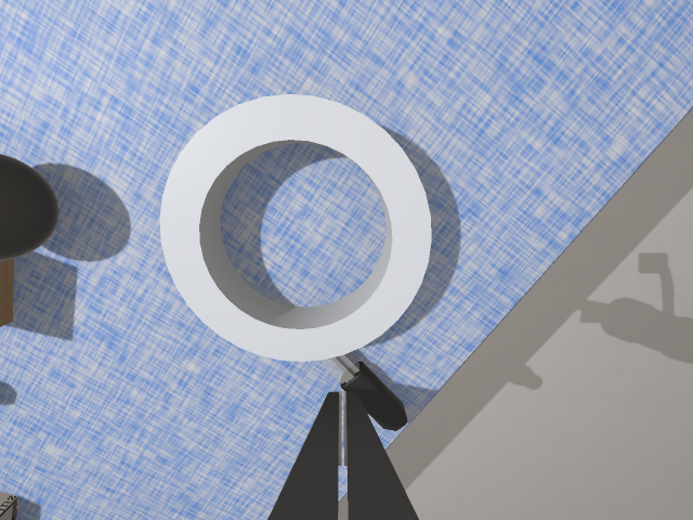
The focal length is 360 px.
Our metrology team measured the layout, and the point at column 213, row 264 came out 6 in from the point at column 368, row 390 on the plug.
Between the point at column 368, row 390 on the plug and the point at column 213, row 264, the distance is 6 in.
